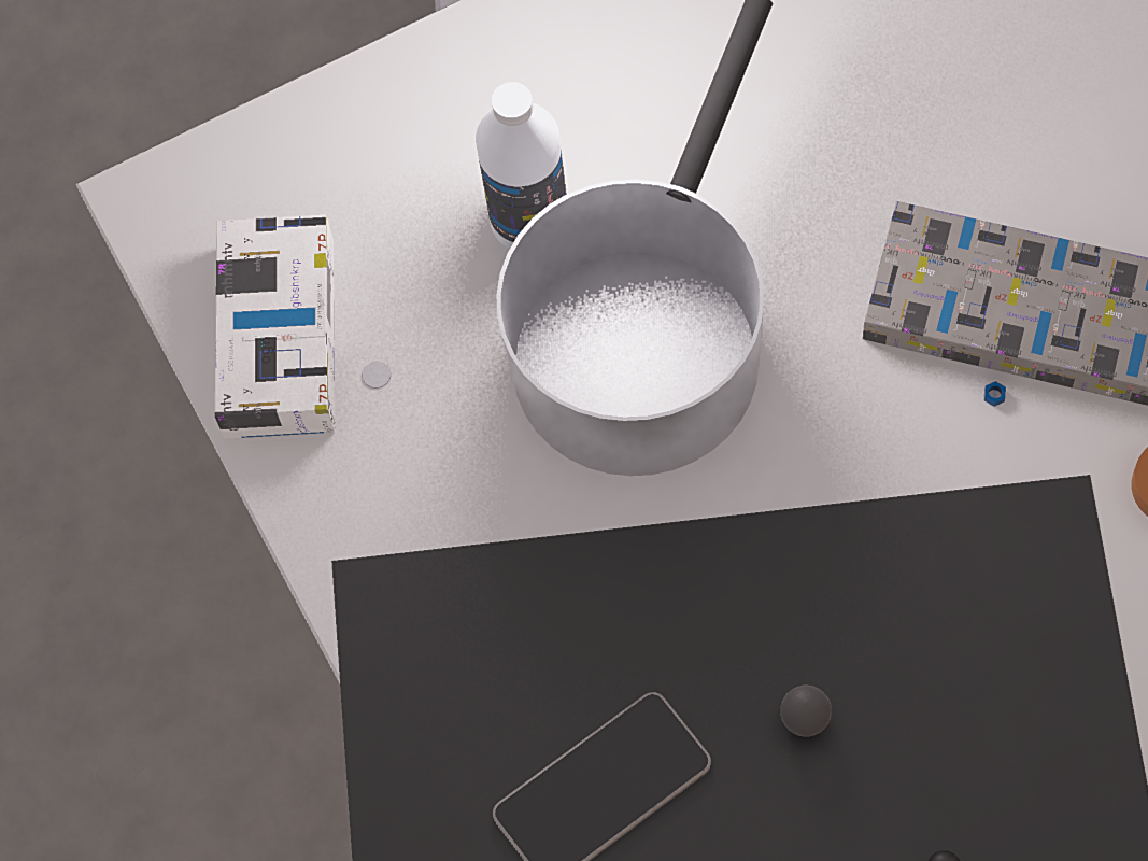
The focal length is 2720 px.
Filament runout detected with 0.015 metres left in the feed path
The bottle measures 0.06 metres across.
